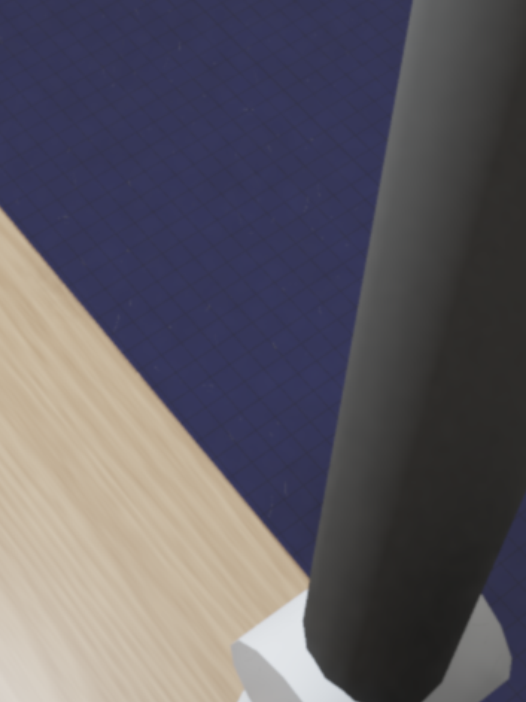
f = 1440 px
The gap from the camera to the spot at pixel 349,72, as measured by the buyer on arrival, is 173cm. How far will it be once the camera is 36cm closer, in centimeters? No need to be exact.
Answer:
137cm
